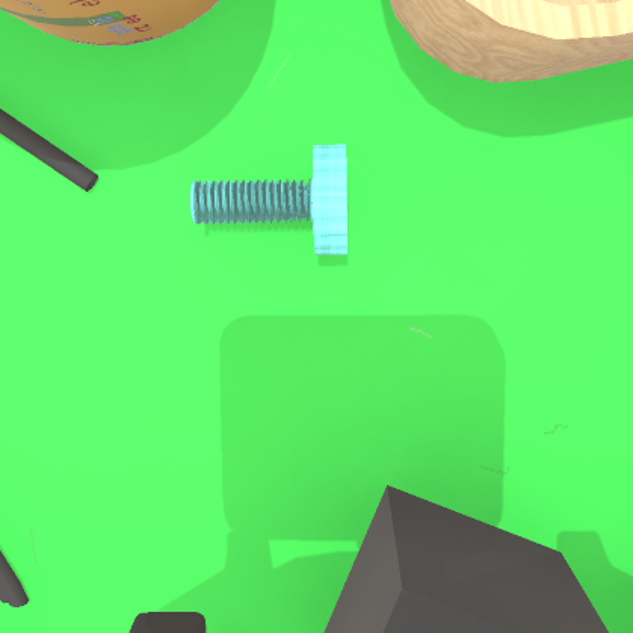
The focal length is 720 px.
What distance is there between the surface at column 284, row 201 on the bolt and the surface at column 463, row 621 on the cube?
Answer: It's about 0.09 meters.
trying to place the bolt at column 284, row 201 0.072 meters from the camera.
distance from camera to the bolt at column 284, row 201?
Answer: Close to 0.155 meters.
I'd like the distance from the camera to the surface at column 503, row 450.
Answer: Looks like 0.179 meters.
